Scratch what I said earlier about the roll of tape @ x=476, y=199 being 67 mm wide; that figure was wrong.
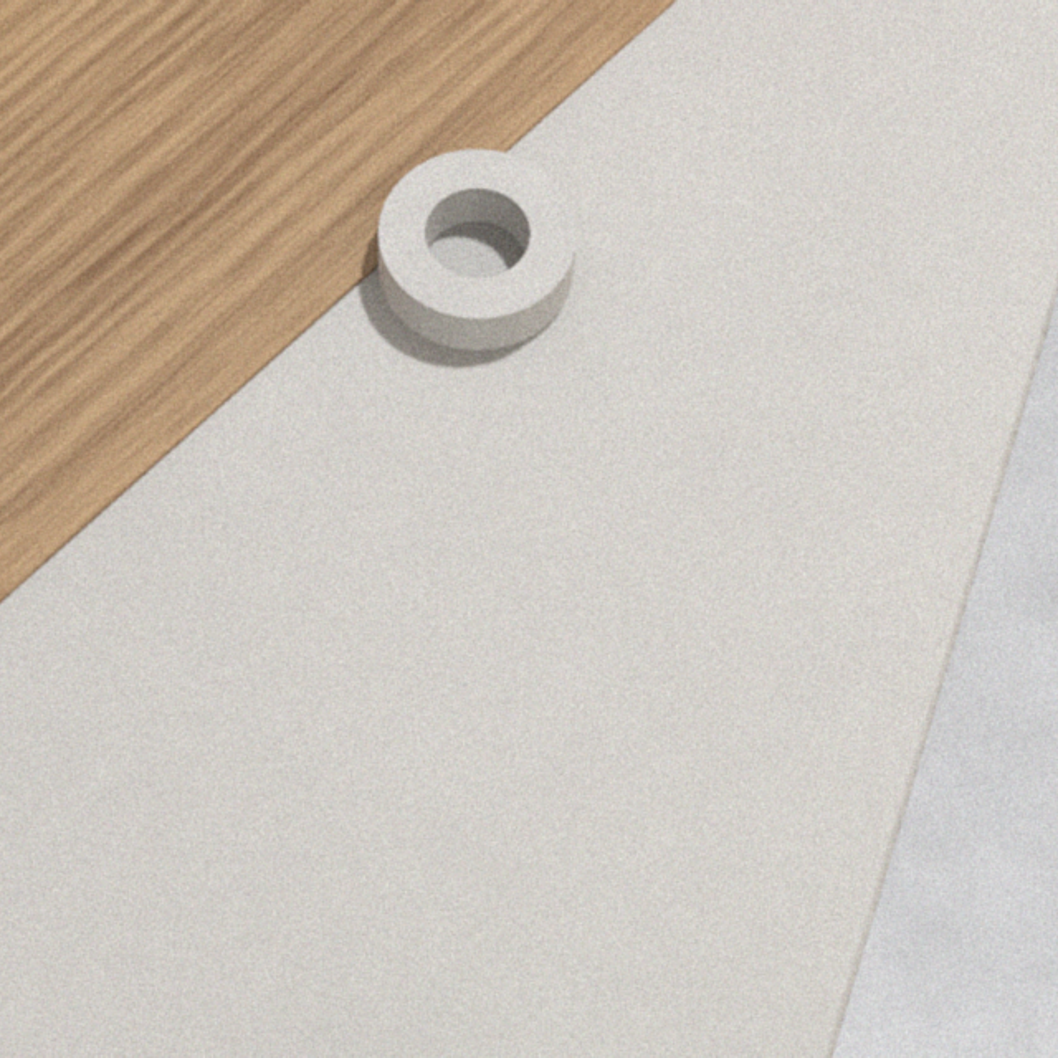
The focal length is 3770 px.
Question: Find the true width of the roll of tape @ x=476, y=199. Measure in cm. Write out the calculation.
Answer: Distance from the camera ≈ 113.7 cm
Endpoints: (379, 249), (574, 249)
Size in pixels = 574 - 379 = 195 px
Actual size = distance from the camera * size in pixels / focal length = 113.7 * 195 / 3770 = 5.9 cm
